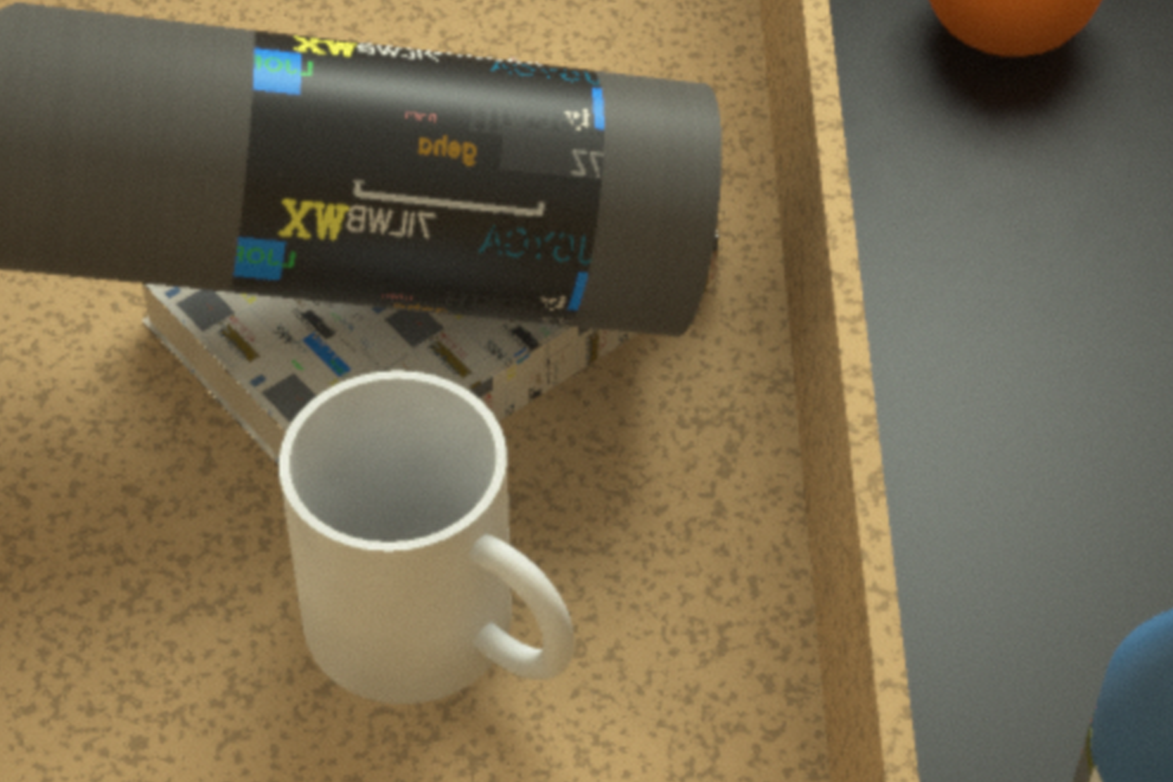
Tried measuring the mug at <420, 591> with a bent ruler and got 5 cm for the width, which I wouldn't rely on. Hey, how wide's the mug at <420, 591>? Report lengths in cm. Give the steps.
Depth ≈ 78.6 cm
Endpoints: (292, 557), (507, 518)
Size in the image = √((507 - 292)² + (557 - 518)²) = 219 px
Focal length ≈ 2520 px
Actual size = depth · size in the image / focal length = 78.6 · 219 / 2520 = 6.8 cm
